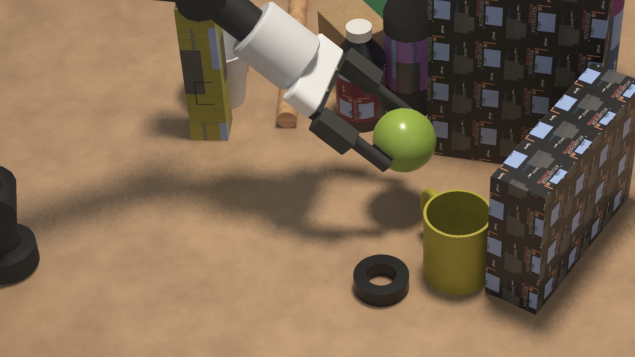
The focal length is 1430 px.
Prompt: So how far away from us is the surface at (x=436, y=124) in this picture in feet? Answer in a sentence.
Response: The surface at (x=436, y=124) has a depth from the camera of 5.4 ft.

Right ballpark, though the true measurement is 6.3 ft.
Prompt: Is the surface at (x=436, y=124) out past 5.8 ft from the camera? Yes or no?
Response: yes

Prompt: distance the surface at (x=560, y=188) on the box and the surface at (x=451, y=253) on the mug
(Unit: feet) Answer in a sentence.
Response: Measured point to point, the surface at (x=560, y=188) on the box and the surface at (x=451, y=253) on the mug are 0.5 ft apart.

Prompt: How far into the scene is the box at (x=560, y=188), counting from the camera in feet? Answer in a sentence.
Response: The distance between the lens and the box at (x=560, y=188) is 5.3 ft.

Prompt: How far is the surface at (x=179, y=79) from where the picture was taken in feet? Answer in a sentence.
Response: The range from the camera to the surface at (x=179, y=79) is 6.9 ft.

